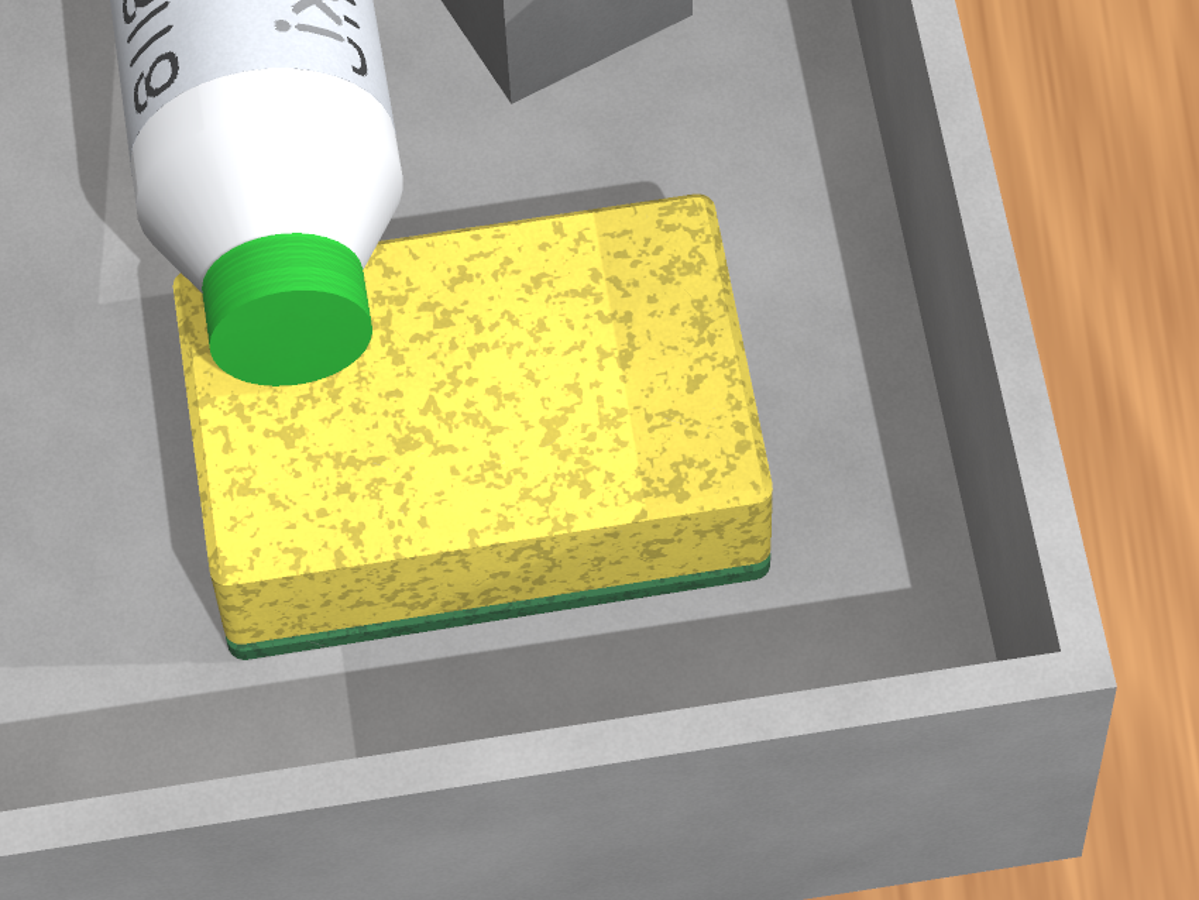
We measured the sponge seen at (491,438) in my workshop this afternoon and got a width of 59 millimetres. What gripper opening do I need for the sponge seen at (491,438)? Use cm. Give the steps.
Real size = 5.9 cm (your figure)
So the width is 5.9 cm.
